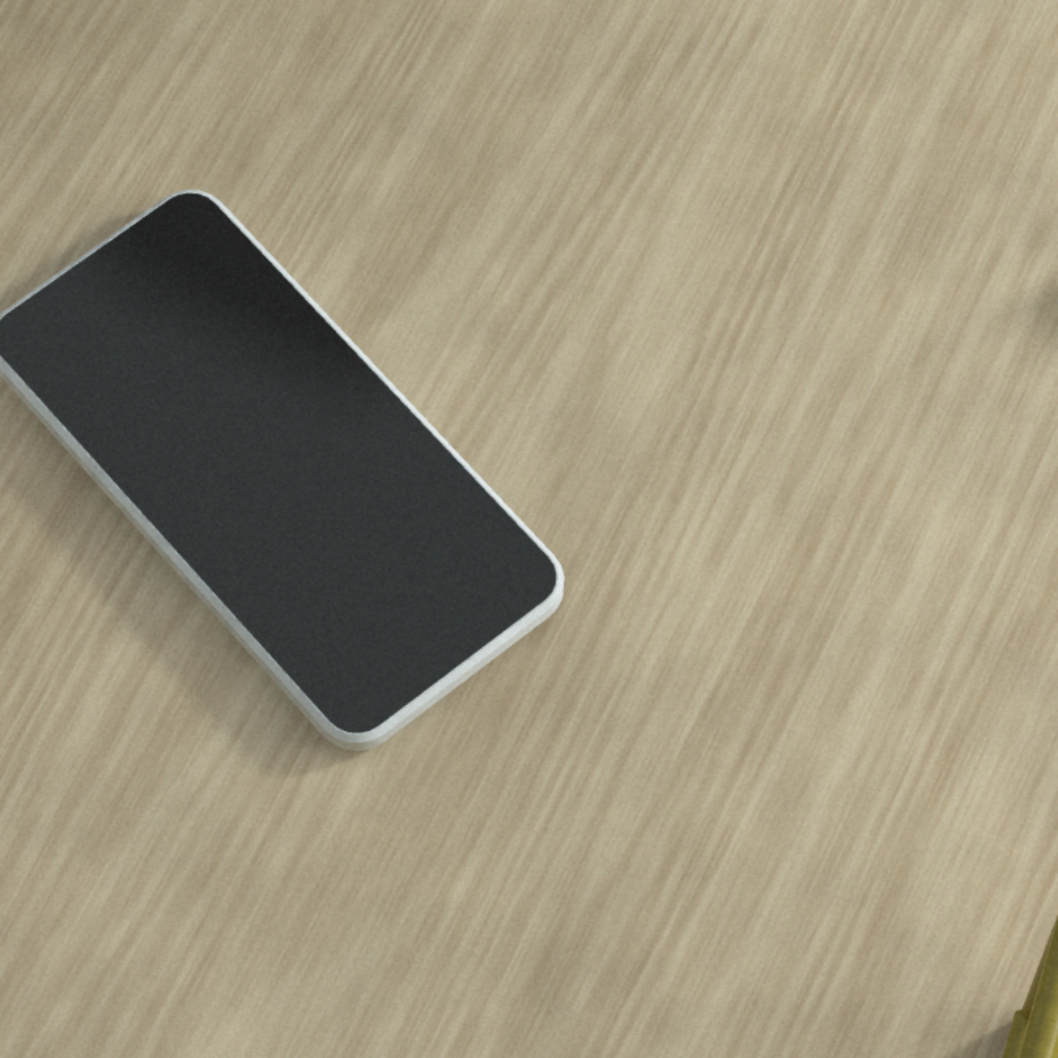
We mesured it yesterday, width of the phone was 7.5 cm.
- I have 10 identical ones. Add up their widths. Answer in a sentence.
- Going by the figure you gave, it's 75 cm.
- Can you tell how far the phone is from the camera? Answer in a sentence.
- The camera is 110.5 cm from the phone.
